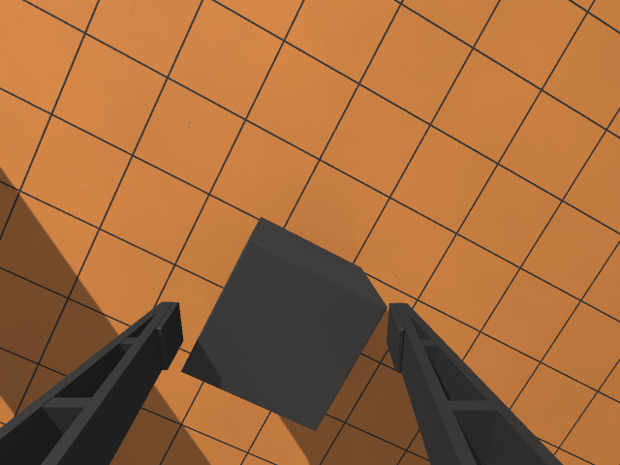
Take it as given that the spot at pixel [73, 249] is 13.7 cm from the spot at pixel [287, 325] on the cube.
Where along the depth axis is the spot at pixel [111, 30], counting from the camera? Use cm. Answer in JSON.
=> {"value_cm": 20}
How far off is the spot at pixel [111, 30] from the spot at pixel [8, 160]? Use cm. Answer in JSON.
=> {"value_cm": 8.8}
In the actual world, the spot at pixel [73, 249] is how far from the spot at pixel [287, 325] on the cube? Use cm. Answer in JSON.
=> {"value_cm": 13.7}
